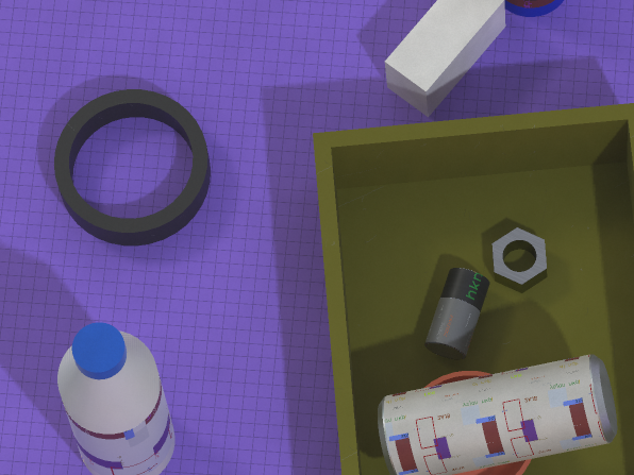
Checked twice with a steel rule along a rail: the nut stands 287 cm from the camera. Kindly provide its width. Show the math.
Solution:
Distance = 287.0 cm, as given
Endpoints: (494, 262), (545, 258)
Size in pixels = √((545 - 494)² + (262 - 258)²) = 51 px
Focal length ≈ 4570 px
True size = distance × size in pixels / focal length = 287.0 × 51 / 4570 = 3.2 cm
